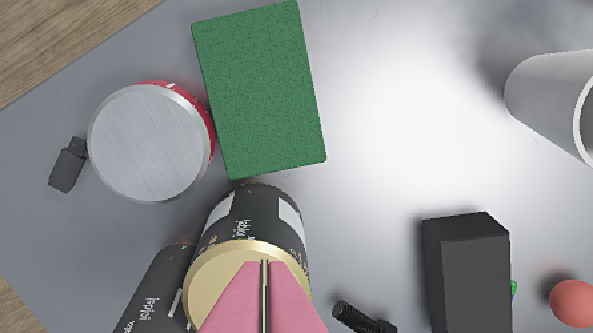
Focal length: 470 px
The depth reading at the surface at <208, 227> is 304 mm.
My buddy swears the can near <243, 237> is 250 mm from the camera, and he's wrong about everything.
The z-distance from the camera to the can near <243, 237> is 260 mm.
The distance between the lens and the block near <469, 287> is 343 mm.
